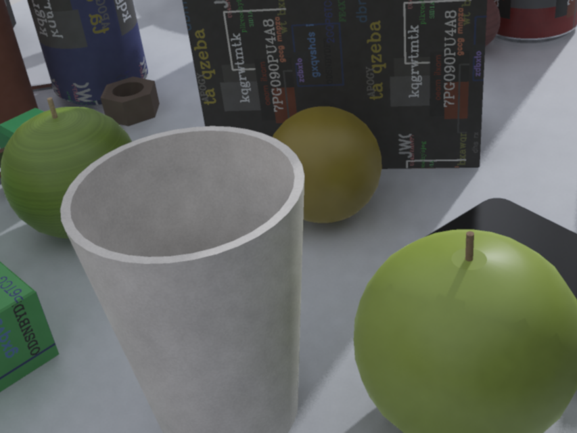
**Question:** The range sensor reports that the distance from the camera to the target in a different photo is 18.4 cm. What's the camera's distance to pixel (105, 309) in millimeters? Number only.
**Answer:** 252

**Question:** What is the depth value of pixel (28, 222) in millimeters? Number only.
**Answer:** 390

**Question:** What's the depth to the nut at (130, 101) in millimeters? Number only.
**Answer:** 499

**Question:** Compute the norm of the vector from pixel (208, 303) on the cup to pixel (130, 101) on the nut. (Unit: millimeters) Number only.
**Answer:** 294

